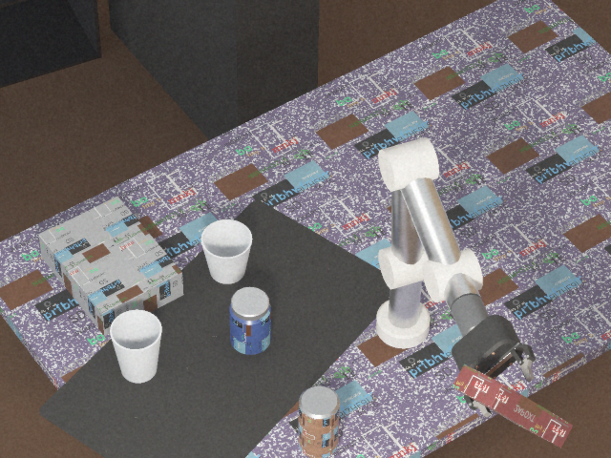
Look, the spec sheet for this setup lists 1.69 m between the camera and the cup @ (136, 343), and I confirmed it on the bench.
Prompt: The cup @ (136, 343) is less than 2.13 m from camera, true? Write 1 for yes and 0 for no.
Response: 1

